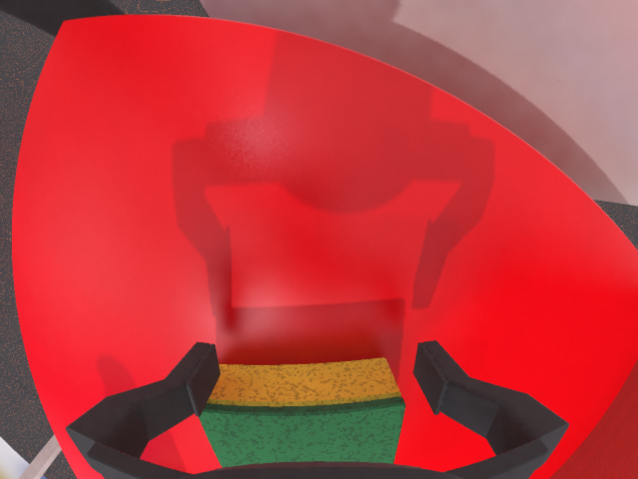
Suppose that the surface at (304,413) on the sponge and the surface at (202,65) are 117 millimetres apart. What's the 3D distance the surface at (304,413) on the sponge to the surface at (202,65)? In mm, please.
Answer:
117mm.
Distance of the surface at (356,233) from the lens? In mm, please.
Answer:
Roughly 89mm.
